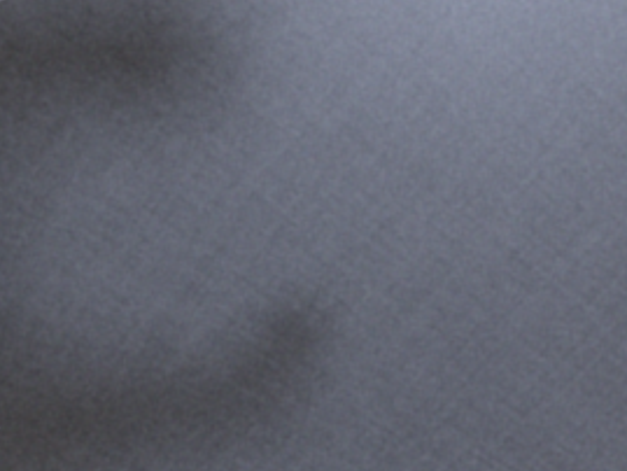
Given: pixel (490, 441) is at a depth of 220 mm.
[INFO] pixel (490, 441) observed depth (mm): 220
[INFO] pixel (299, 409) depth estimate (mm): 213
